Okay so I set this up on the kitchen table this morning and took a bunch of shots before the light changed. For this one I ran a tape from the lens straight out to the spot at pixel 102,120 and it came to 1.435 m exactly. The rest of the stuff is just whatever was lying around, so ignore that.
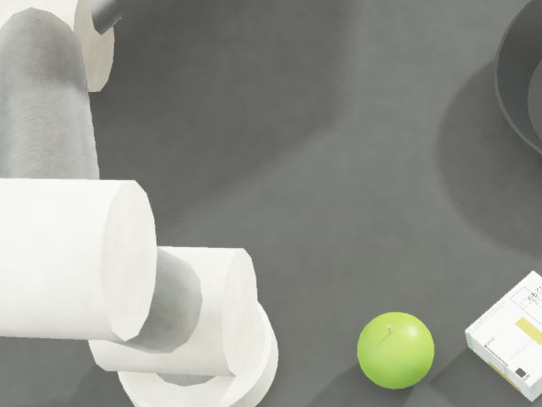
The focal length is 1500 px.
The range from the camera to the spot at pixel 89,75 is 1.362 m.
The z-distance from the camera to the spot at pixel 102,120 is 1.435 m.
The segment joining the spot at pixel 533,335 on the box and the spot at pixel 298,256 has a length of 0.229 m.
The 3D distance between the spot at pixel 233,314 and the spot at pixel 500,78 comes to 0.341 m.
